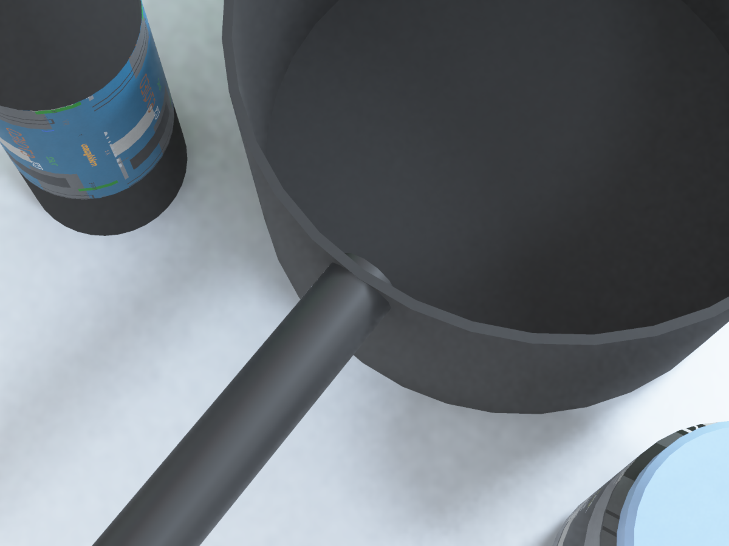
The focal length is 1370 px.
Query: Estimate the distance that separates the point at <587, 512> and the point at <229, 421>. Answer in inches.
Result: 4.6 inches.
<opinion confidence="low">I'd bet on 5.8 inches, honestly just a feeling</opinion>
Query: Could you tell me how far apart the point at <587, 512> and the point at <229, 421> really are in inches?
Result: 4.6 inches.
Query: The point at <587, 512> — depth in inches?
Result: 16.1 inches.
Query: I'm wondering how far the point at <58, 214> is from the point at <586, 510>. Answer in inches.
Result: 8.6 inches.
